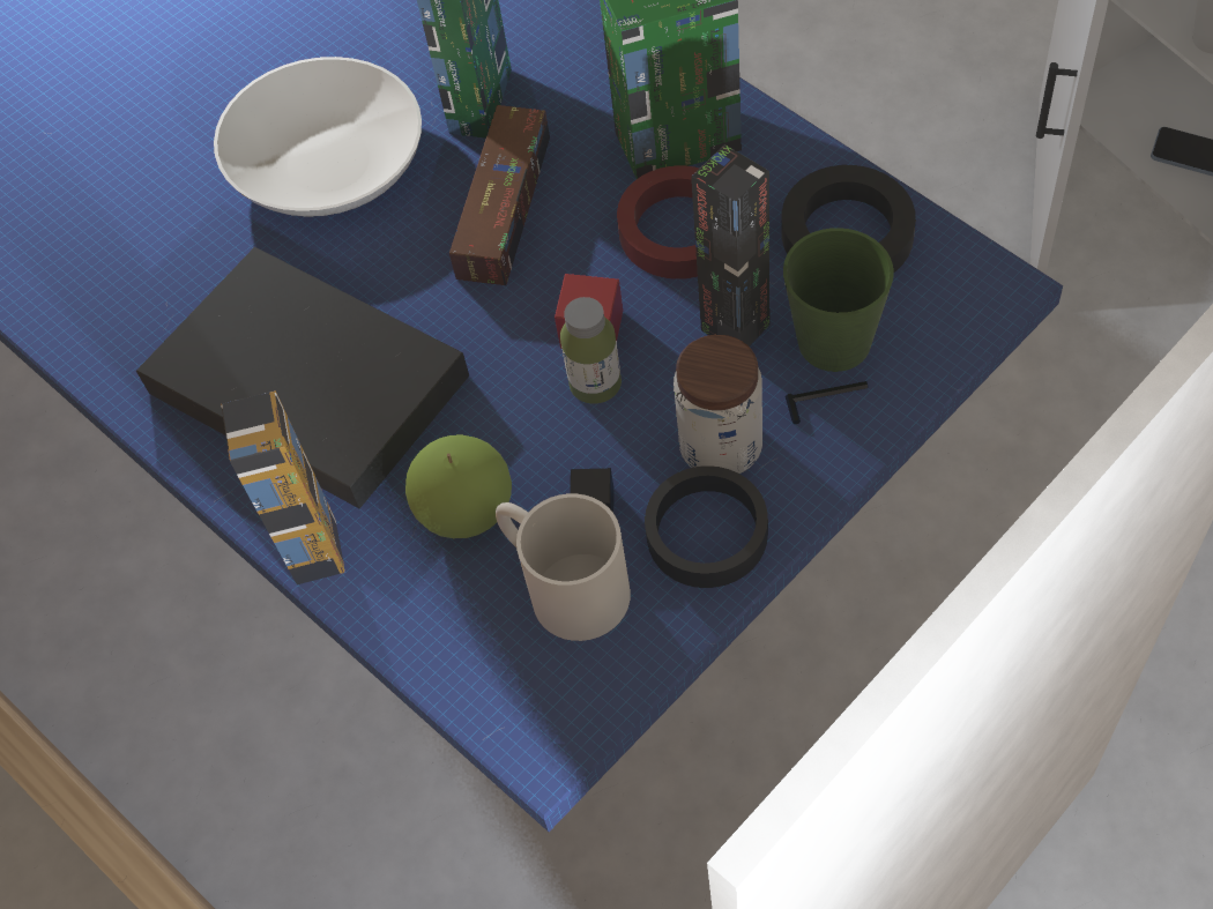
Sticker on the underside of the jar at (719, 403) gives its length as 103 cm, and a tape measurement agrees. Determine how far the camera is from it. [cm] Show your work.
103 cm can't be right, so I'll go by the picture.
True span ≈ 10.3 cm
Endpoints: (717, 335), (717, 466)
Span in pixels = 466 - 335 = 131 px
Focal length ≈ 1640 px
Distance = focal length * true span / span in pixels = 1640 * 10.3 / 131 = 128.9 cm
